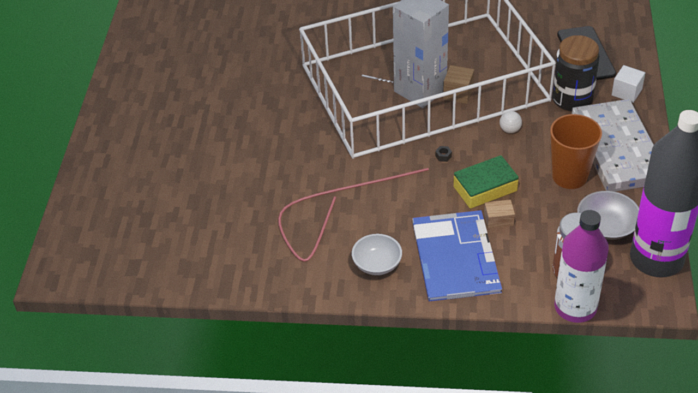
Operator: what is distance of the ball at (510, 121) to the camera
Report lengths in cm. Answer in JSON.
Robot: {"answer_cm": 208}
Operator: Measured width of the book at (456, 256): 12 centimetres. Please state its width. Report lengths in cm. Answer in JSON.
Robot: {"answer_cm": 12}
